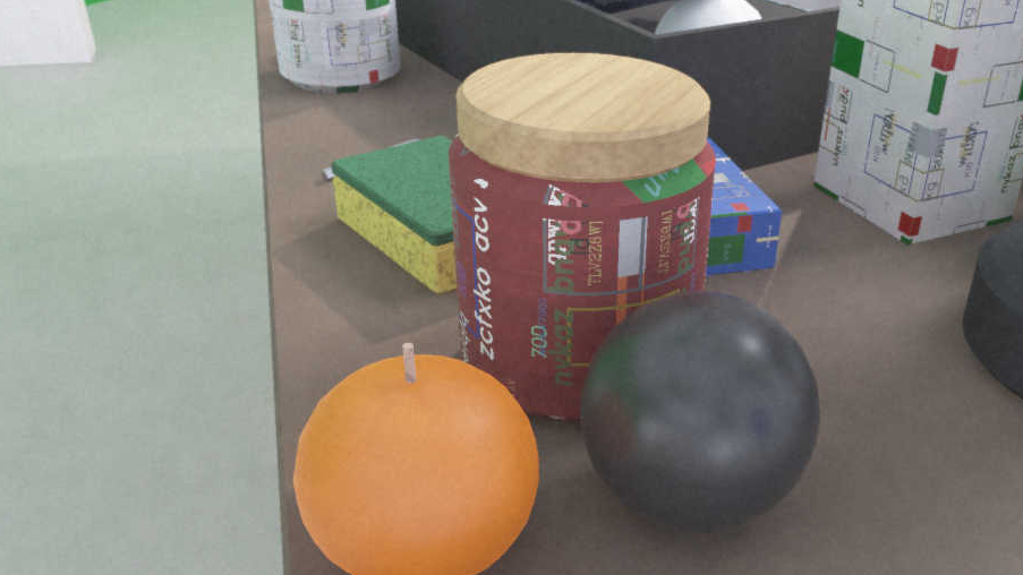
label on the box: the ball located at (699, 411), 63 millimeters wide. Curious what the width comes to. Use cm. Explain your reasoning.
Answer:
Physical size = 6.3 cm (given)
No estimate is needed, so the answer is 6.3 cm.
